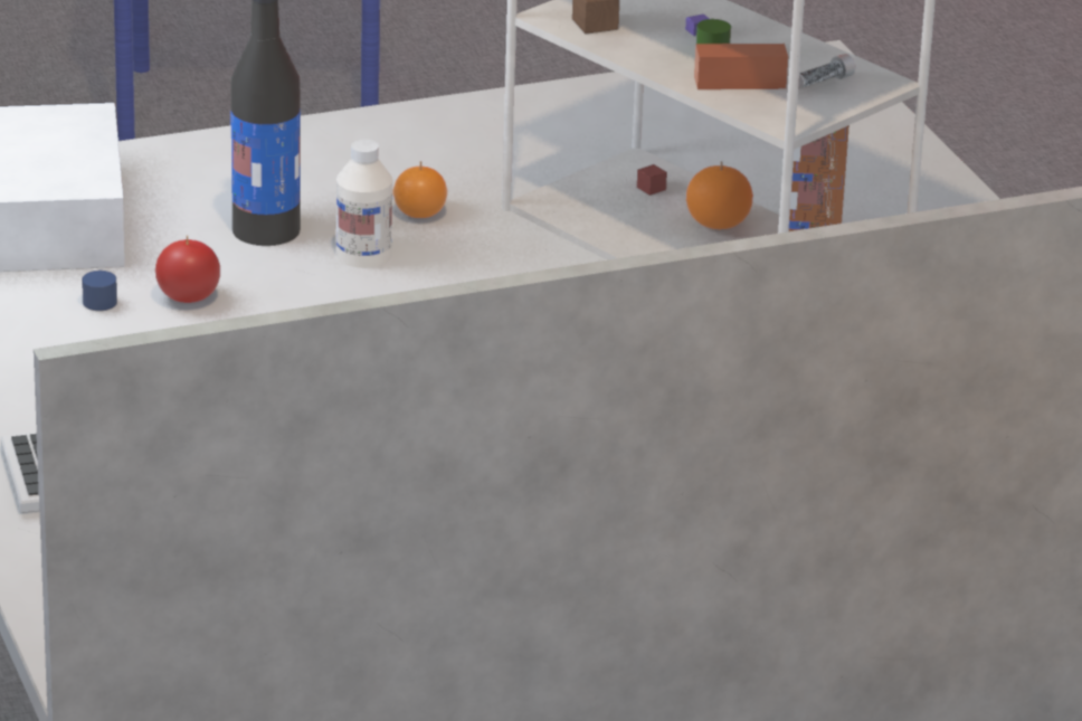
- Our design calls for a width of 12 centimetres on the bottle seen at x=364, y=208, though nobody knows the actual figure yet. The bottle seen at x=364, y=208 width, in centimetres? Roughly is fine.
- 6 centimetres
